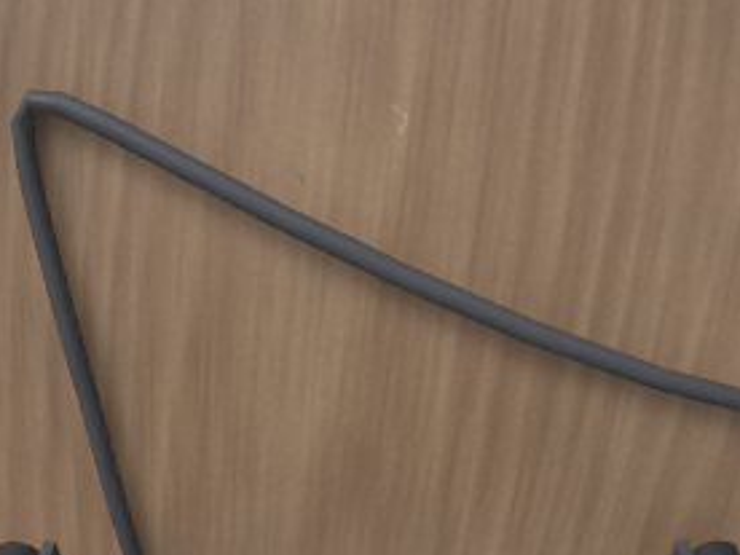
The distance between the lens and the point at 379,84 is 3.6in.
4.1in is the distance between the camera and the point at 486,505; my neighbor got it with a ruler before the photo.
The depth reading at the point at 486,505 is 4.1in.
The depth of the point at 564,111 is 3.5in.
